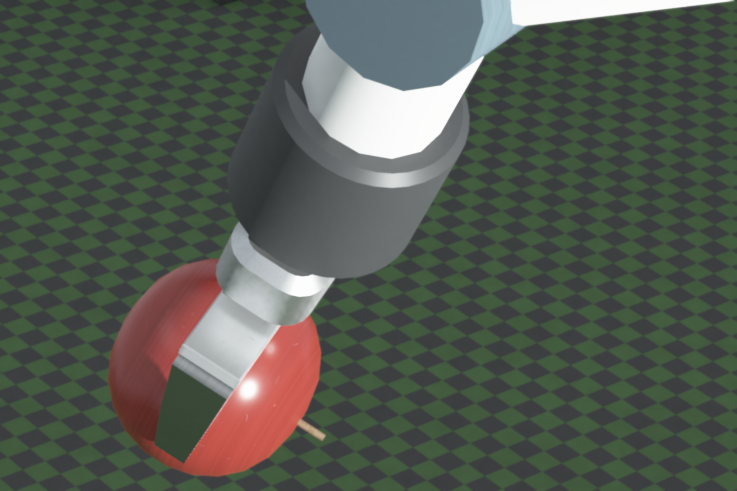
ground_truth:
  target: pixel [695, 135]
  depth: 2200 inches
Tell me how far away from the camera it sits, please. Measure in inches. I think there's been a mix-up: it looks like 141.7 inches, not 2200 inches.
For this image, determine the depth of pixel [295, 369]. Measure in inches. I'd say 40.4 inches.
